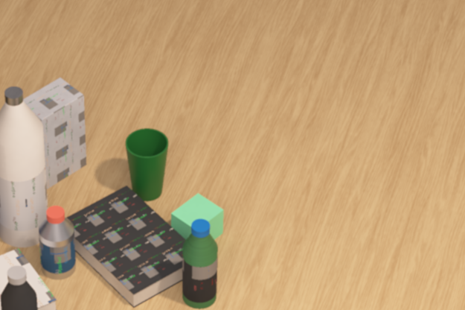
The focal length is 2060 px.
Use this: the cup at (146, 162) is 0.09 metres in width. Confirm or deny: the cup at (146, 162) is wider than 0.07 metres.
yes

